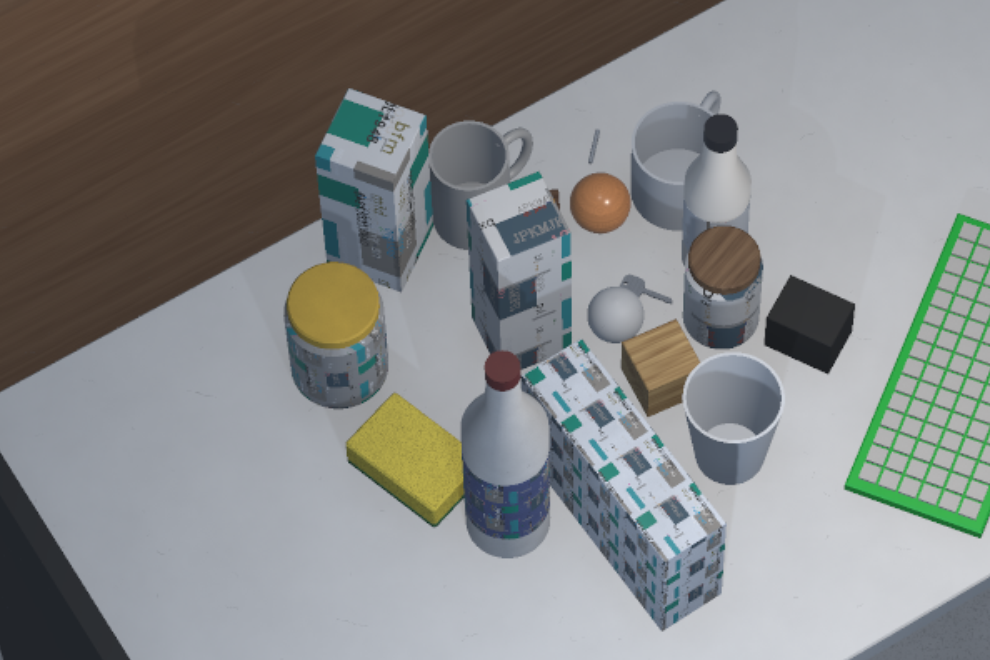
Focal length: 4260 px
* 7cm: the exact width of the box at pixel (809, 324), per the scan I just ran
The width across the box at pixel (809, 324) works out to 7cm.
